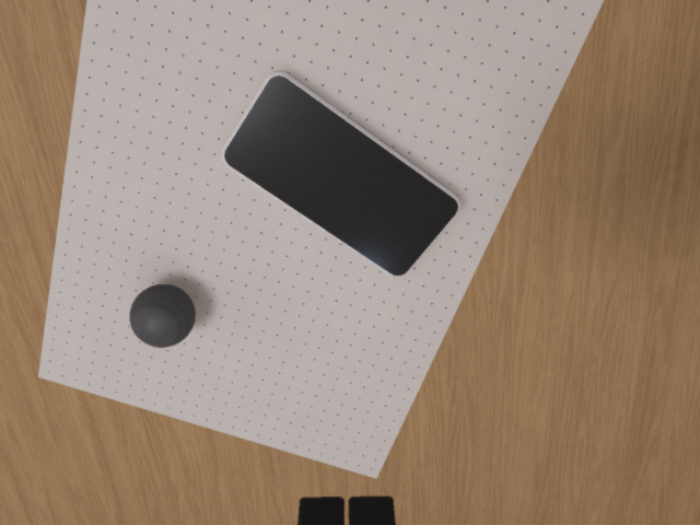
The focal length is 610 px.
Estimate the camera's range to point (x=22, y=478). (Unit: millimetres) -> Estimated at 513 millimetres.
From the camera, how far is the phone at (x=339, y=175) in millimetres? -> Roughly 374 millimetres.
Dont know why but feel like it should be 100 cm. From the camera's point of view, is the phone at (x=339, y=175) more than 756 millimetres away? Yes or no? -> No.
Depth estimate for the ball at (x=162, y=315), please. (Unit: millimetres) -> The camera is 389 millimetres from the ball at (x=162, y=315).
